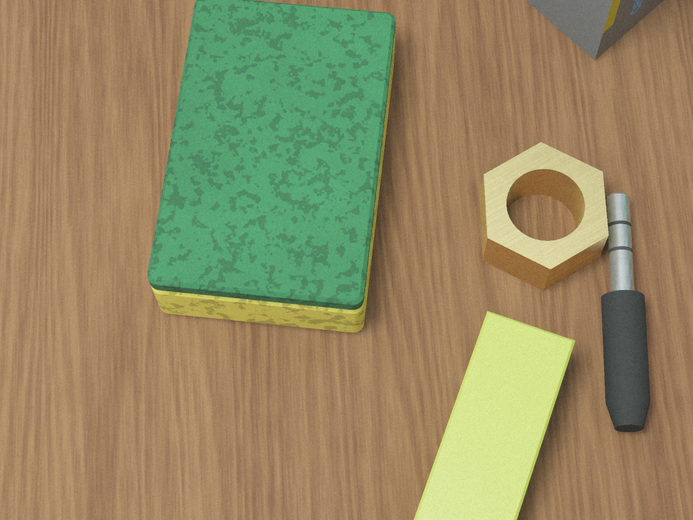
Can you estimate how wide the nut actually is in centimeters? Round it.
About 4 centimeters.
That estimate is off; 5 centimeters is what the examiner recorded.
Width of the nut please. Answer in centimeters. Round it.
5 centimeters wide.
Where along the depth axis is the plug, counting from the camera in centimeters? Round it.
Depth: 52 centimeters.
